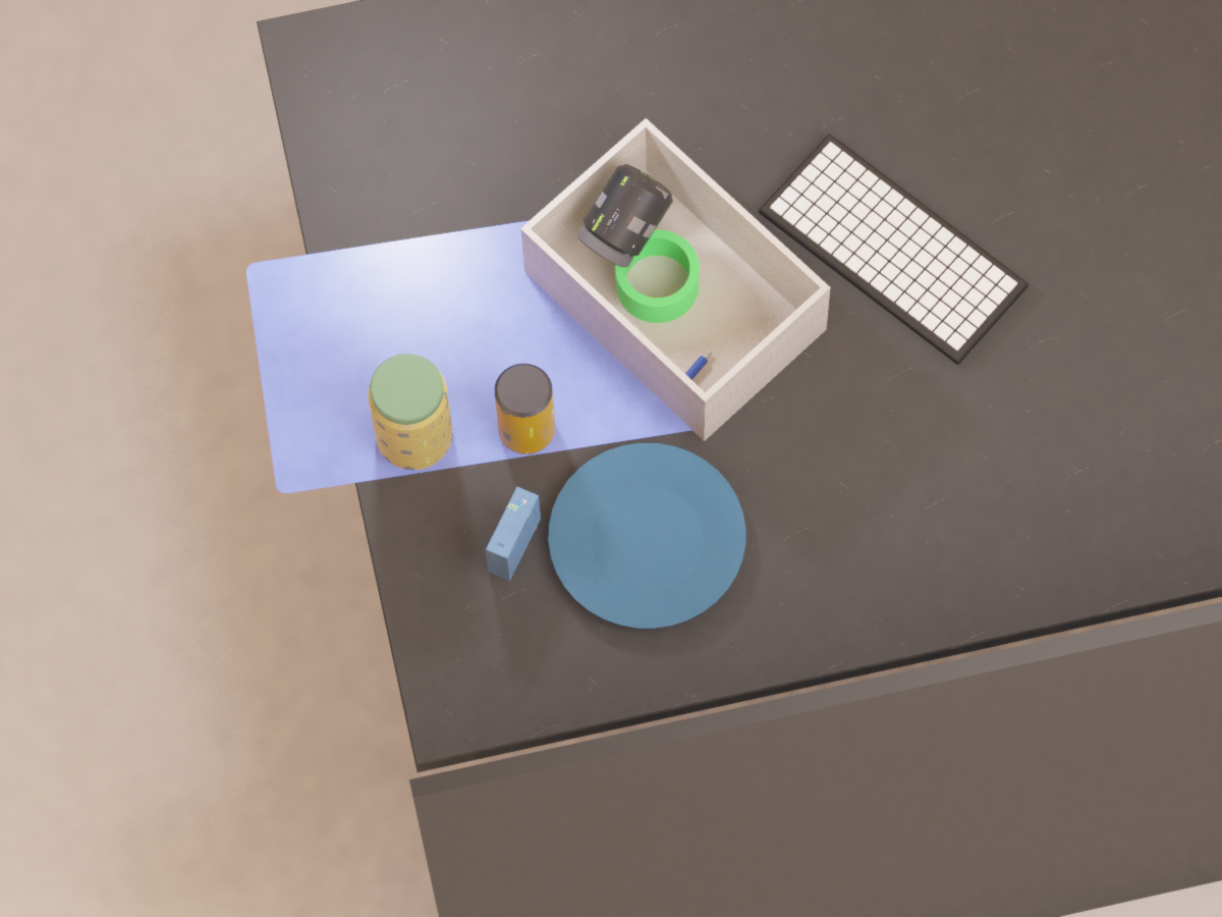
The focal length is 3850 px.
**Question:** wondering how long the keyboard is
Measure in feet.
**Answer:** 1 foot

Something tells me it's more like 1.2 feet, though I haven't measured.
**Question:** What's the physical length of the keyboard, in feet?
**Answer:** 1 foot

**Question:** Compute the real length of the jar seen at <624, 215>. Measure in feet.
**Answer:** 0.4 feet

